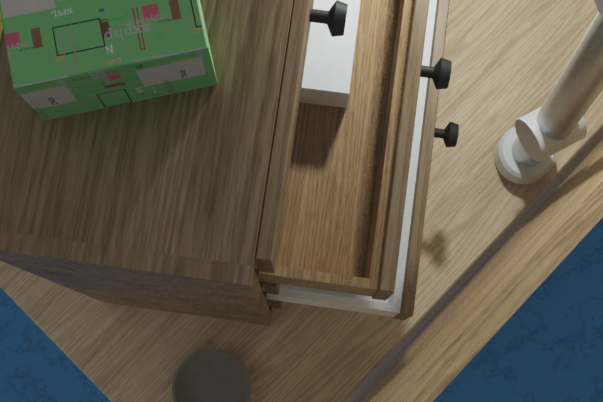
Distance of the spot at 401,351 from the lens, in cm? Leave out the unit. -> 116
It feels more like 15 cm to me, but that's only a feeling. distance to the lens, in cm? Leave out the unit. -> 116
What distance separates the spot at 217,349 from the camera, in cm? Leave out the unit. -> 106
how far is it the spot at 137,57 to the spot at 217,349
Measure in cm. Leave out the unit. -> 55
